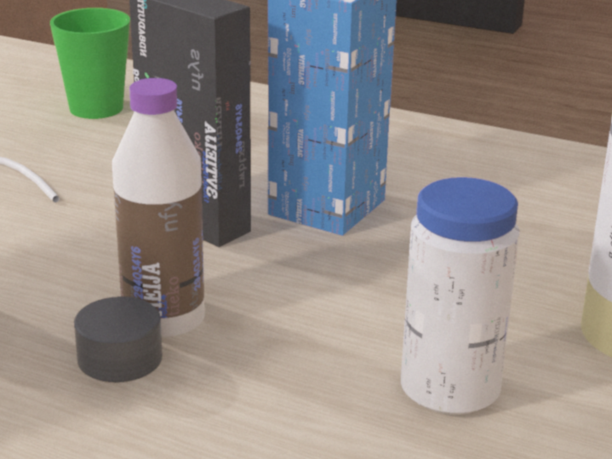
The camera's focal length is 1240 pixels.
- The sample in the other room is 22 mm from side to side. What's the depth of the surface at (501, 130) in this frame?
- That's 1168 mm.
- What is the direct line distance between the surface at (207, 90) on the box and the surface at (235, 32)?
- Estimated: 46 mm.
